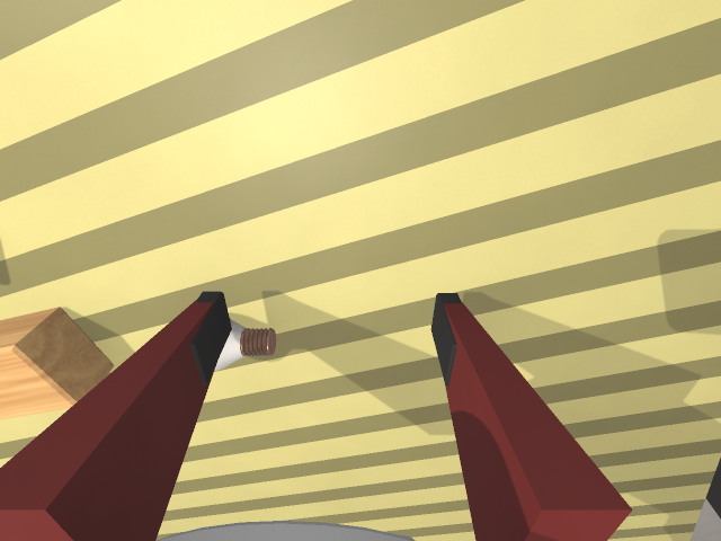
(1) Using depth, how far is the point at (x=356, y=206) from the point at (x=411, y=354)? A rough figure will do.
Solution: 3in
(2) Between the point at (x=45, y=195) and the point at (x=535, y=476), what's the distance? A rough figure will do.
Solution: 7in
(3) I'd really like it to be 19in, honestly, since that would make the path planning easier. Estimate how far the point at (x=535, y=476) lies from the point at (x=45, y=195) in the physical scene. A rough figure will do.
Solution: 7in
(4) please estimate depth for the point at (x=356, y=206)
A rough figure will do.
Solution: 5in
